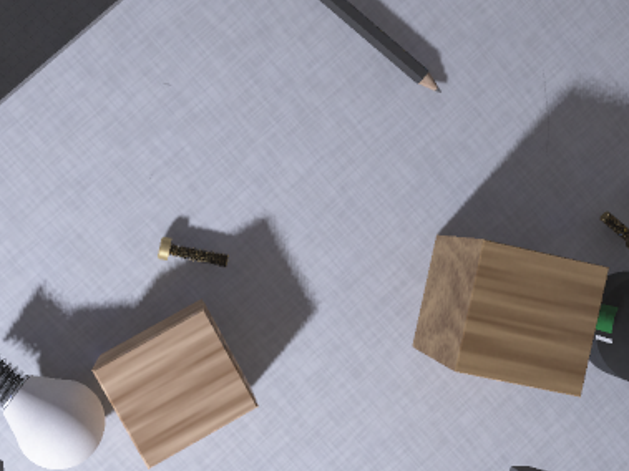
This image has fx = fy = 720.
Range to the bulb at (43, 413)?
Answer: Its depth is about 10.1 inches.
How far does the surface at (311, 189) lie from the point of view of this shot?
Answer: I'd say 12 inches.
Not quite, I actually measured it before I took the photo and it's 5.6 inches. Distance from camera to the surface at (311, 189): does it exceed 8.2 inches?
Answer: No
